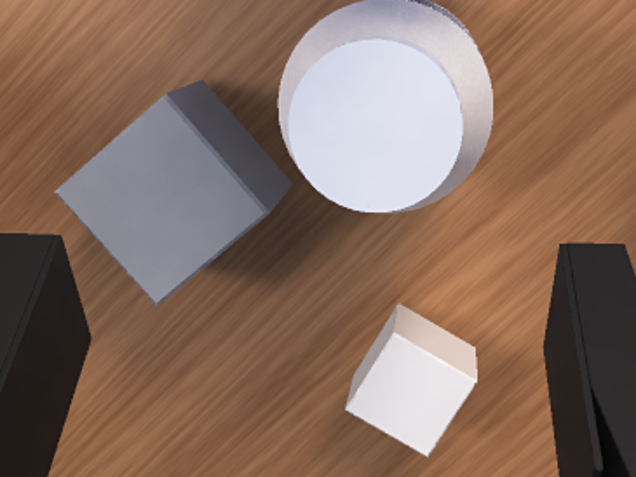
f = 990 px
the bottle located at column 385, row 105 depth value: 168 mm
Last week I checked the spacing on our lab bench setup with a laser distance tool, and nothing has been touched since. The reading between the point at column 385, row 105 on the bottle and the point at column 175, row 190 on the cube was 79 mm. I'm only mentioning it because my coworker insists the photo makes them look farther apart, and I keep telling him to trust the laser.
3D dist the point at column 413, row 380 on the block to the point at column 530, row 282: 43 mm
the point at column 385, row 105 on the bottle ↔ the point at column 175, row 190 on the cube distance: 79 mm
